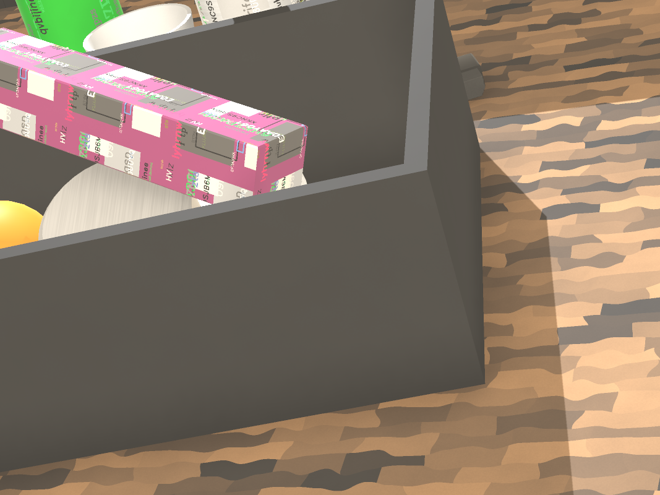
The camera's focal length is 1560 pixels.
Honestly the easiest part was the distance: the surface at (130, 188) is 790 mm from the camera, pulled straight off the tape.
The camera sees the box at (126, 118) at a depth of 764 mm.
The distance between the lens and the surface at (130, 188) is 790 mm.
